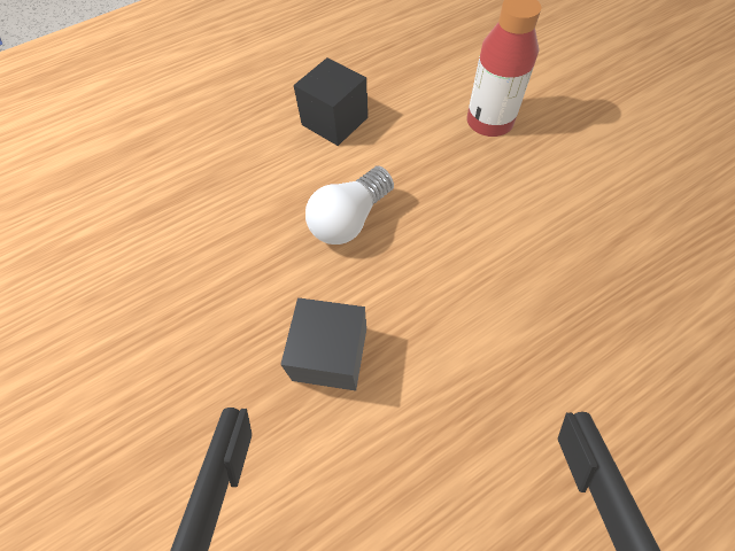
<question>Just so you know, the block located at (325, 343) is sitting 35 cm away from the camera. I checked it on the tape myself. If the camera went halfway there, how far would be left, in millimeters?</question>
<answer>175 millimetres</answer>
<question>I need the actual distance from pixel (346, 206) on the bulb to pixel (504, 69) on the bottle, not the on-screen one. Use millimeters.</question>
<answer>208 millimetres</answer>
